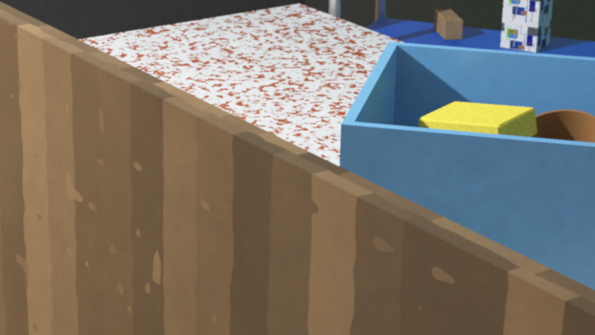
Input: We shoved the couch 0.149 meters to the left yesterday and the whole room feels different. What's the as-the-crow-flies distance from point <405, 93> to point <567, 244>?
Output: 0.355 meters.
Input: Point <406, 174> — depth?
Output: 1.642 meters.
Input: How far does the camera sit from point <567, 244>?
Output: 1.632 meters.
